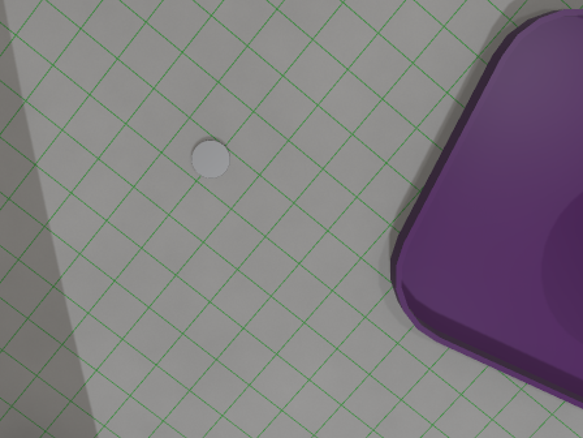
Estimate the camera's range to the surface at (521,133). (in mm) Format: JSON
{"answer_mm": 380}
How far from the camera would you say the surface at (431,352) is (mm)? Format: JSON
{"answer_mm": 404}
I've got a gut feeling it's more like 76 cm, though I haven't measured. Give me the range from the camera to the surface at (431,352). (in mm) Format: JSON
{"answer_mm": 404}
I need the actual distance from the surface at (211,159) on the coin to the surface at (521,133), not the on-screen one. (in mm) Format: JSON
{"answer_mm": 145}
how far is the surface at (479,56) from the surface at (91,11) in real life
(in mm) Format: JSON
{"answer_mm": 179}
